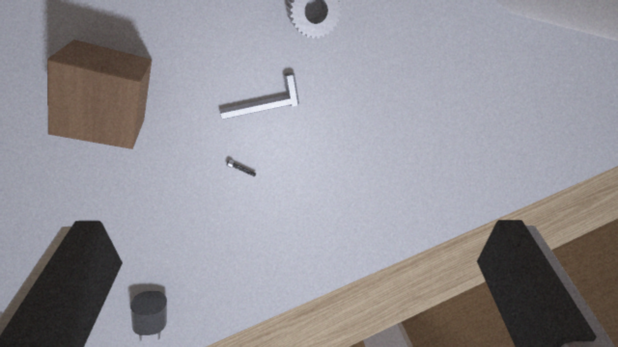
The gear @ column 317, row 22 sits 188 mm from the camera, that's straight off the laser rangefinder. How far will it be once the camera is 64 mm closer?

124 mm

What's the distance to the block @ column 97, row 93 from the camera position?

161 mm

